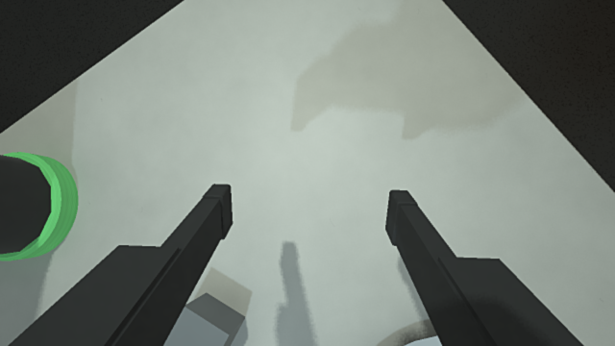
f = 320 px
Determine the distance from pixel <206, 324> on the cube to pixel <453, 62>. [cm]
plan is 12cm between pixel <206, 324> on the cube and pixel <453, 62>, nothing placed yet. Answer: about 27cm
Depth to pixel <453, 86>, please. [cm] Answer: about 25.3cm
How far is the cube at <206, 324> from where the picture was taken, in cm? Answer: about 21.3cm
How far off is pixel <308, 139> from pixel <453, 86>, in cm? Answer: about 12.3cm
